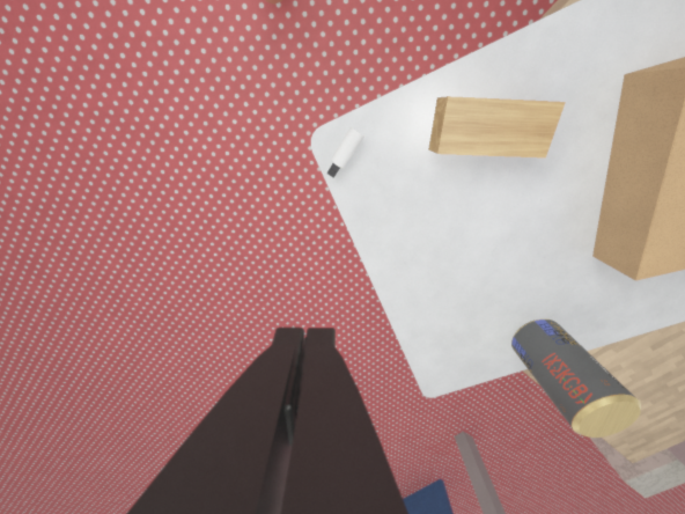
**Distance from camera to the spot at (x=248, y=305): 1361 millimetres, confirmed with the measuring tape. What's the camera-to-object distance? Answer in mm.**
1361 millimetres

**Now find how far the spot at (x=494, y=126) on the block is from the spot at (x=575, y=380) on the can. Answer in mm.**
270 millimetres

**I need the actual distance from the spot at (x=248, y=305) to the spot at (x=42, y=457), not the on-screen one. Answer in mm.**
1914 millimetres

